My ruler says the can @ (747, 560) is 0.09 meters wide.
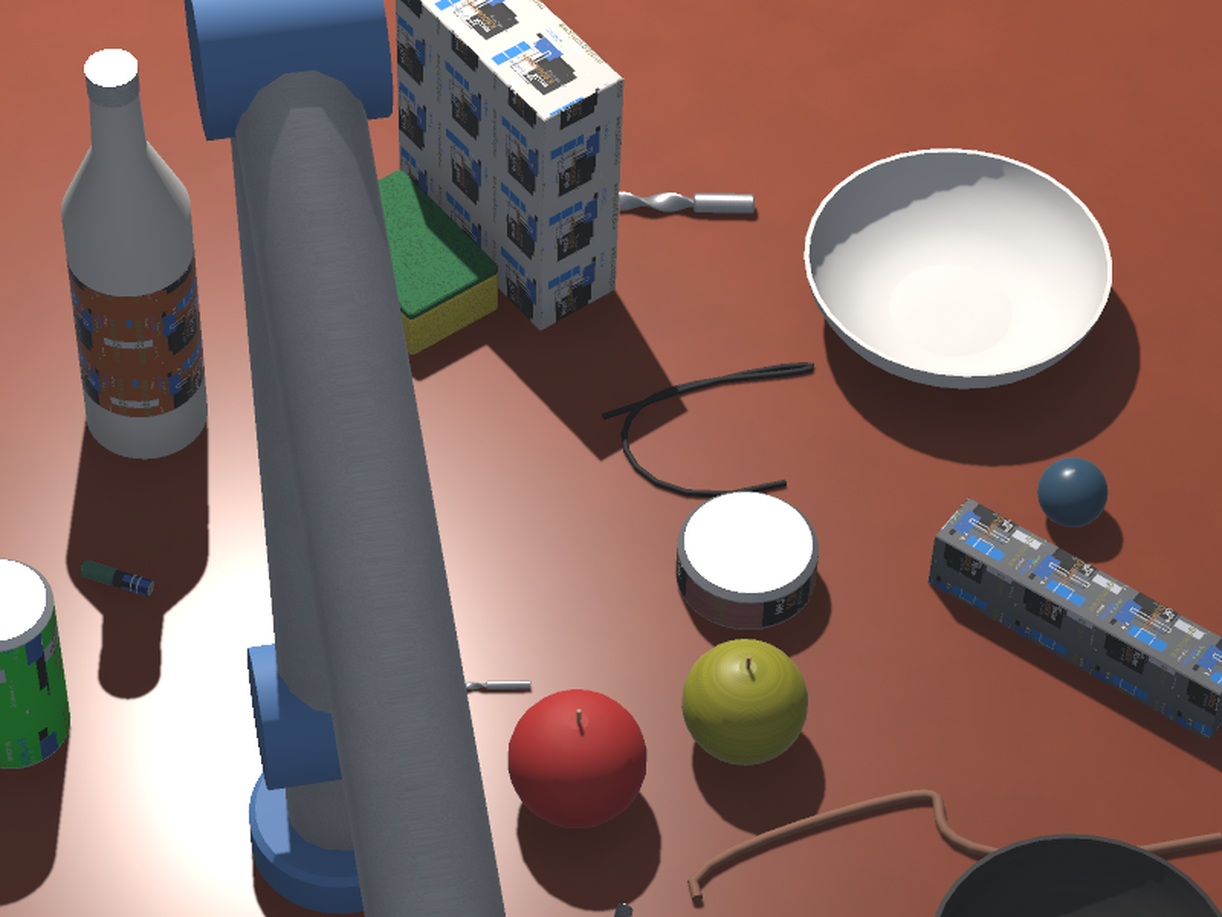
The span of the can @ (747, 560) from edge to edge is 0.09 meters.
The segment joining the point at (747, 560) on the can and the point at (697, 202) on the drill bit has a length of 0.34 meters.
